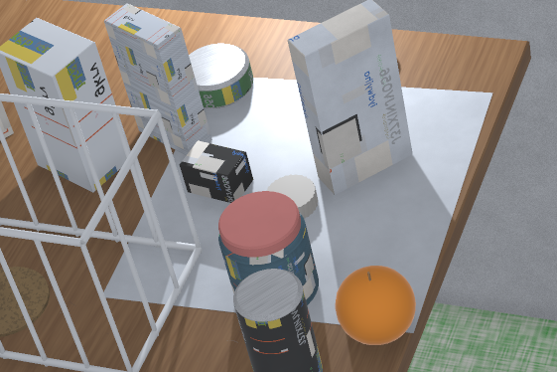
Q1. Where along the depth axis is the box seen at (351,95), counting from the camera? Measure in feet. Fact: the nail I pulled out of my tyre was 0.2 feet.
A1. ~5.6 feet

